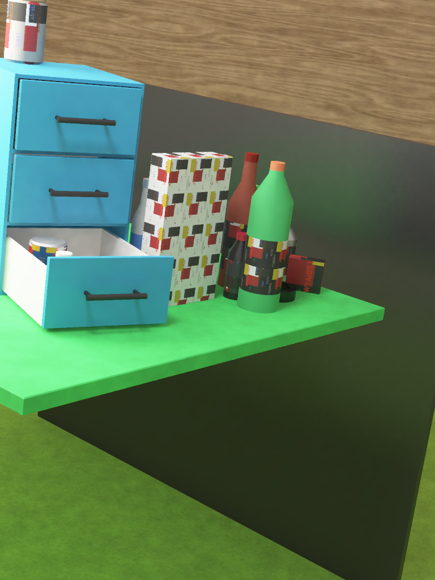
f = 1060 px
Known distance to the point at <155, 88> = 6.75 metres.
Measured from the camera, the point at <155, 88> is 6.75 metres away.
